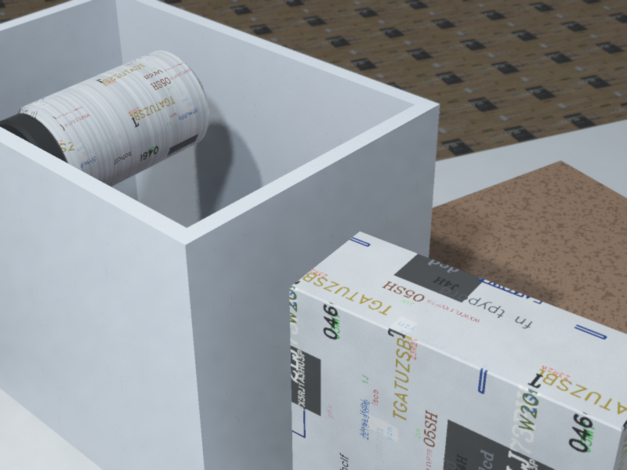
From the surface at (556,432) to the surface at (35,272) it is 0.328 meters.
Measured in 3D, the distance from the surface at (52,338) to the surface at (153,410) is 0.094 meters.
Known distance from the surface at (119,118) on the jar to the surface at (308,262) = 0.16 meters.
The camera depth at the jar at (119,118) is 0.641 meters.
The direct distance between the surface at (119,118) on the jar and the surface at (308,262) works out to 0.16 meters.
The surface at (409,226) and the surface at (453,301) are 0.171 meters apart.
